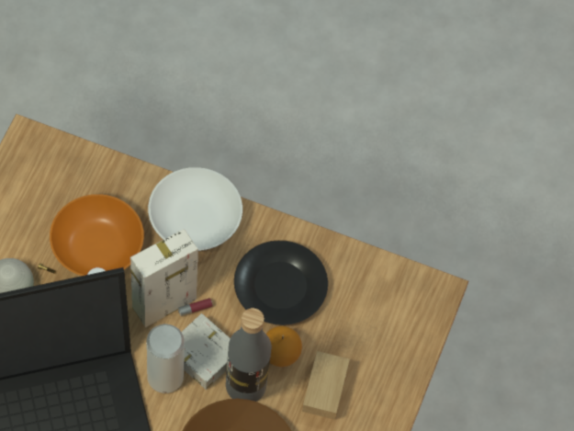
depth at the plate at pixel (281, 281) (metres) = 2.8
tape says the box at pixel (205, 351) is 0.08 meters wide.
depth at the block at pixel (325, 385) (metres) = 2.47
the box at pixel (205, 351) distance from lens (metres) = 2.49
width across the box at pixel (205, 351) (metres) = 0.08
